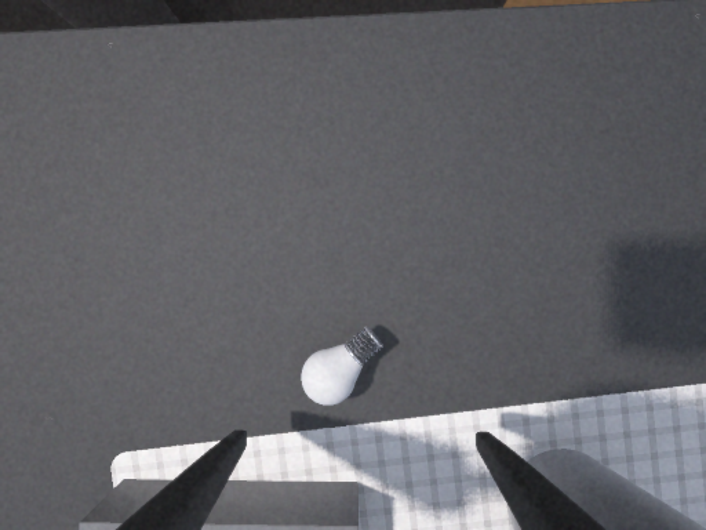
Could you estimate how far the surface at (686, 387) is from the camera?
The camera is 17.5 centimetres from the surface at (686, 387).
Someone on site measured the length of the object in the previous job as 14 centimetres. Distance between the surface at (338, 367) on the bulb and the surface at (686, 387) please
About 15.7 centimetres, straight-line.
